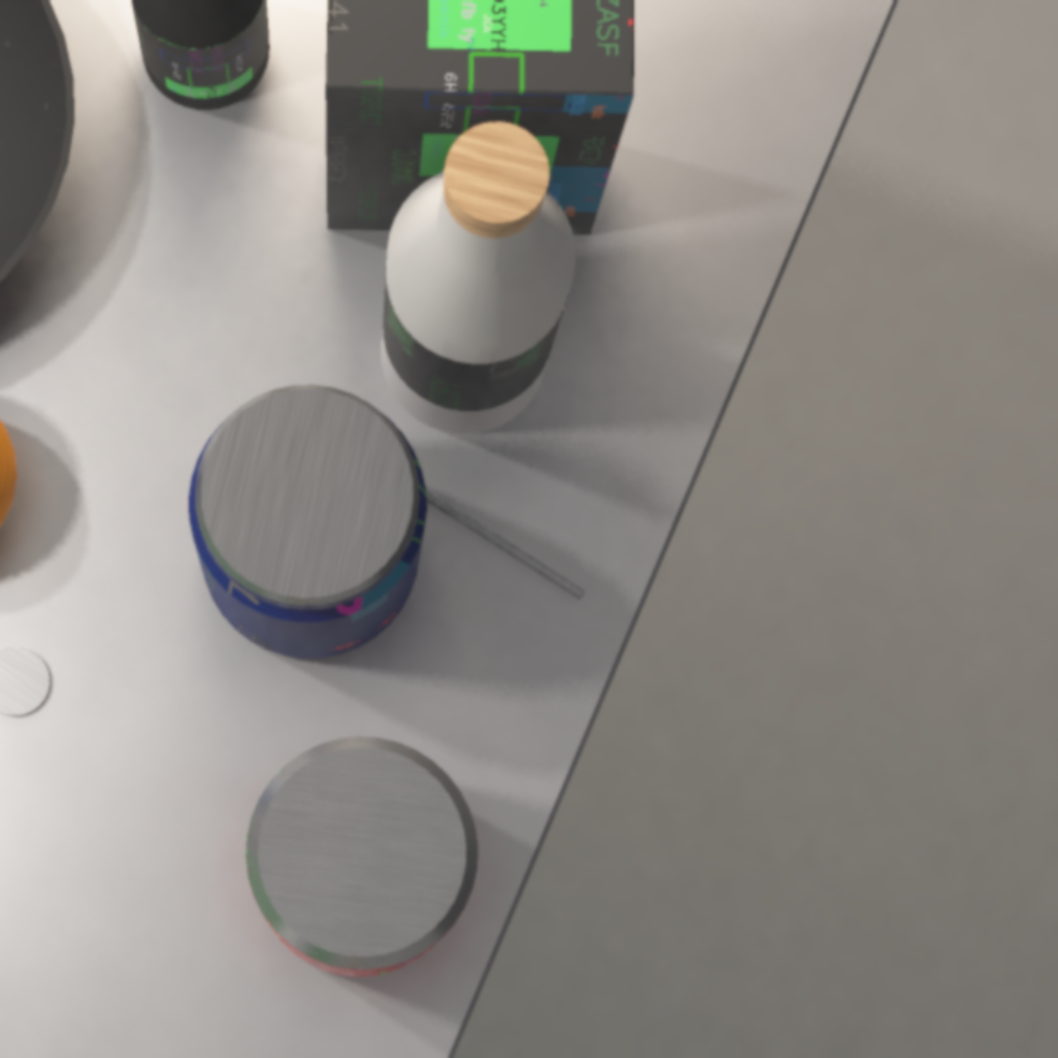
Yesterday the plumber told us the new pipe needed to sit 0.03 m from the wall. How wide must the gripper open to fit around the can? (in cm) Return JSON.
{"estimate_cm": 7.4}

